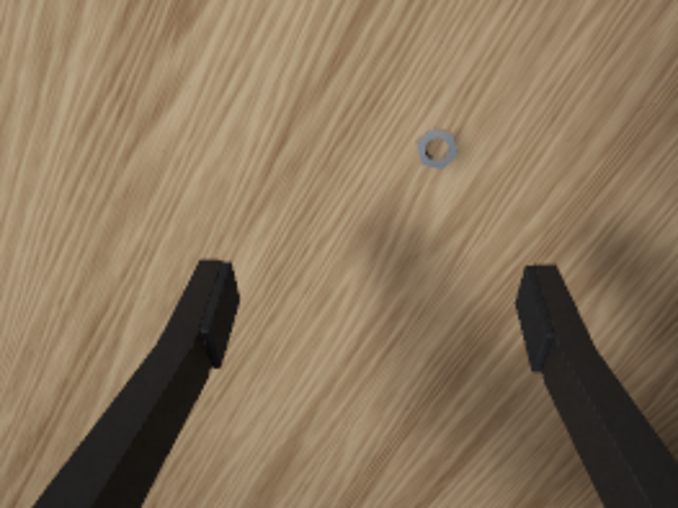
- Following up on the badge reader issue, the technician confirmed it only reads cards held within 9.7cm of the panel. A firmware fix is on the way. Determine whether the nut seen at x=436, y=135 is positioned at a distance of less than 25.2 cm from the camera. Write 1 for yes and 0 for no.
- 1
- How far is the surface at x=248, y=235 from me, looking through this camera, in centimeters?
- 20.6 cm
